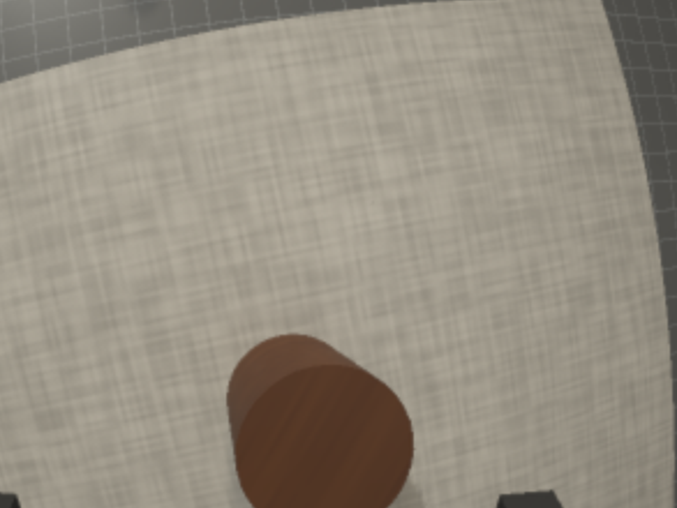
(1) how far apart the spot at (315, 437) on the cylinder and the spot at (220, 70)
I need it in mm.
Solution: Approx. 173 mm.
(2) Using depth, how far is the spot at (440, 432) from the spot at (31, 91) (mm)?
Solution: Approx. 258 mm.
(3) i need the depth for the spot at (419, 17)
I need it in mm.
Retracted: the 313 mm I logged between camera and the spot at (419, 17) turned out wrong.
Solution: Approx. 295 mm.
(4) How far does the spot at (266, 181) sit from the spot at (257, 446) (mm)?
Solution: Approx. 130 mm.
